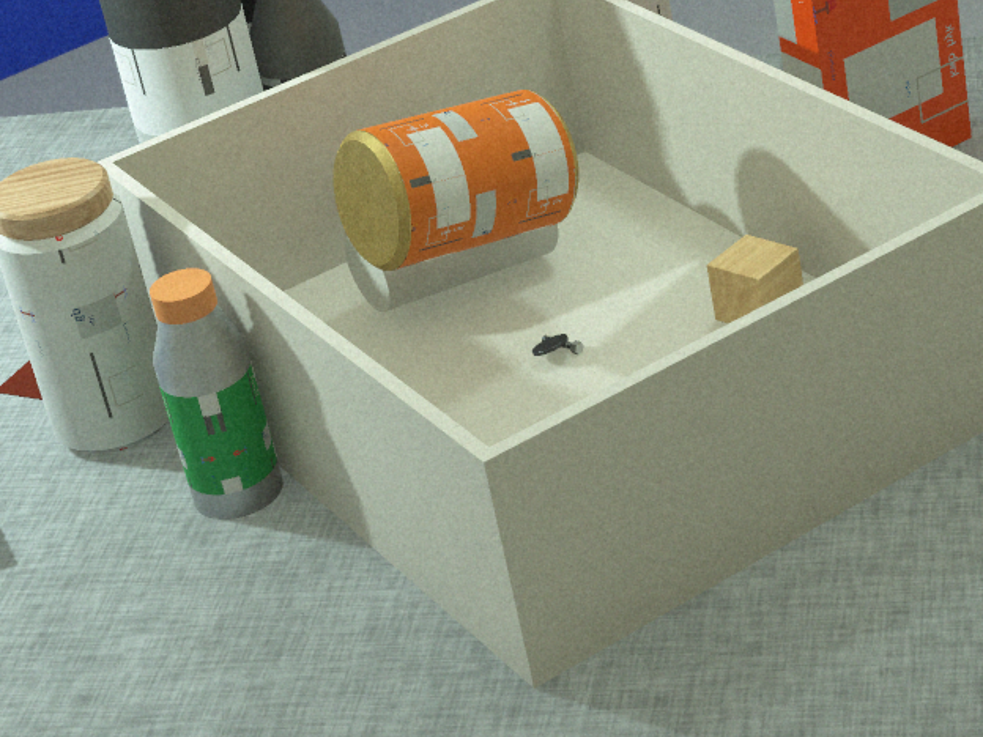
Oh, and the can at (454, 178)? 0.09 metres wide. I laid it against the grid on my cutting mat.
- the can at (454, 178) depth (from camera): 1.55 metres
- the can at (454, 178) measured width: 0.09 metres
